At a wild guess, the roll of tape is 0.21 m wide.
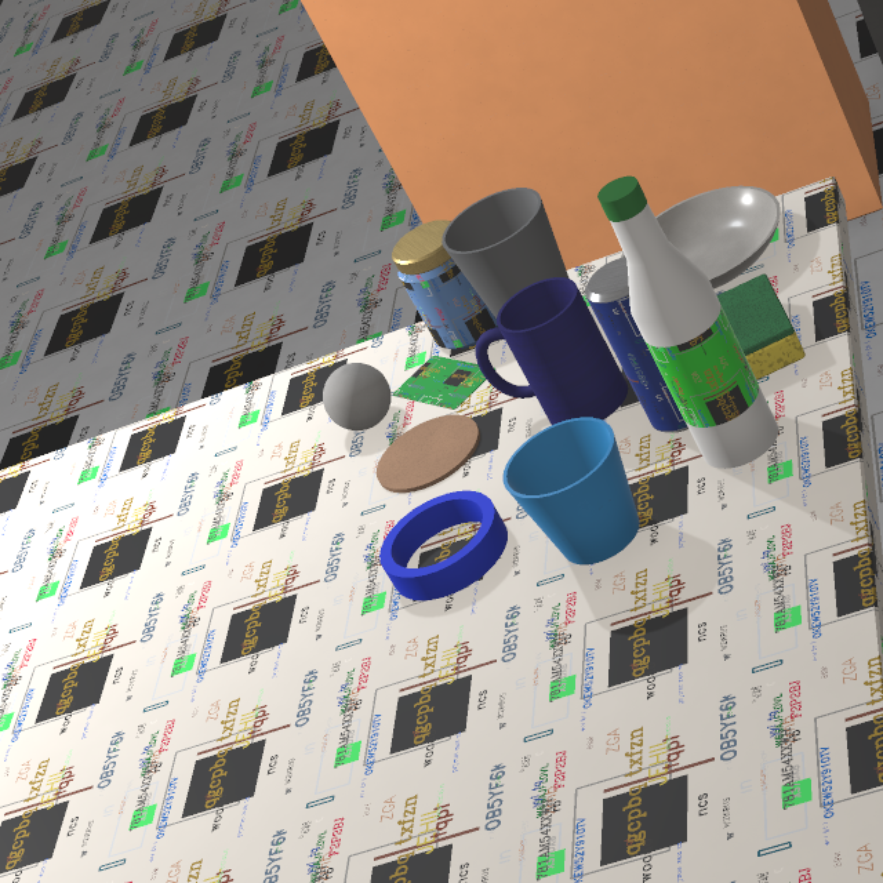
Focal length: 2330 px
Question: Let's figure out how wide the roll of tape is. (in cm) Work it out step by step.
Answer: Depth: about 173.0 cm
Edge pixels: (389, 576), (498, 514)
Size in pixels = sqrt((498 - 389)^2 + (576 - 514)^2) = 125 px
Actual size = depth * size in pixels / focal length = 173.0 * 125 / 2330 = 9.3 cm
